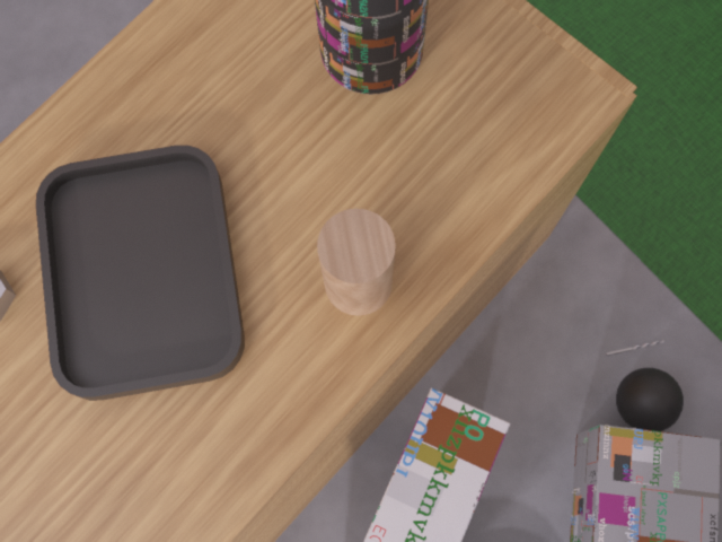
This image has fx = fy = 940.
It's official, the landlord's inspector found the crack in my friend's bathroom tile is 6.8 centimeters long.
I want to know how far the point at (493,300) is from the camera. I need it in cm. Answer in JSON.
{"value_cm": 87}

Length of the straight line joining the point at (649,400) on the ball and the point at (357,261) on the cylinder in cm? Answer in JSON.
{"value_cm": 41}

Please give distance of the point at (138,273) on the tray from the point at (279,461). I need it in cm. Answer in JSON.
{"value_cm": 14}

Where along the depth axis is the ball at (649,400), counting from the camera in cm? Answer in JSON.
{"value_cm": 79}

